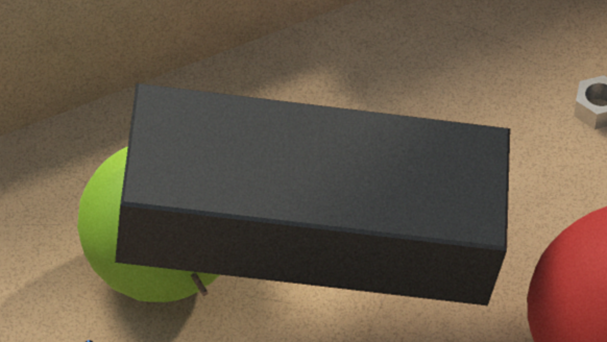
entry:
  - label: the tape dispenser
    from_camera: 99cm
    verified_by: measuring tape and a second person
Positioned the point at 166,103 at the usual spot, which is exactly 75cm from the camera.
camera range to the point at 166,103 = 75cm.
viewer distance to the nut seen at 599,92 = 87cm.
